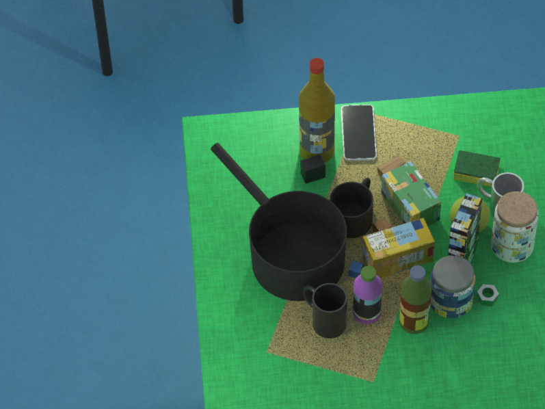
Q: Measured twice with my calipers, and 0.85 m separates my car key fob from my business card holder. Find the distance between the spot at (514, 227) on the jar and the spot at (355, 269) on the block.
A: roughly 0.34 m
